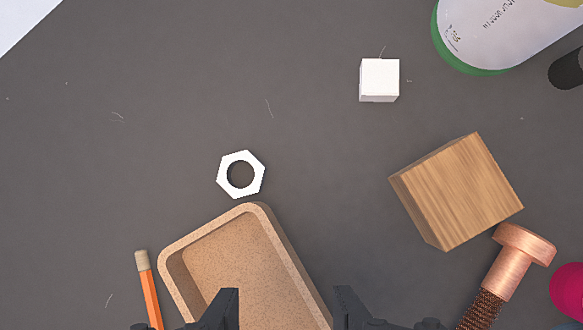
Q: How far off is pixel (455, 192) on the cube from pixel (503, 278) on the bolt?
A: 2.3 inches
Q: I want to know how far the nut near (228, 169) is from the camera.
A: 10 inches
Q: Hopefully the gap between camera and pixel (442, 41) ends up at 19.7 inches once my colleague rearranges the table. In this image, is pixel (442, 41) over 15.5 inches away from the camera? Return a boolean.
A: false
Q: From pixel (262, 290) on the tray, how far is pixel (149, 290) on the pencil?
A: 2.7 inches
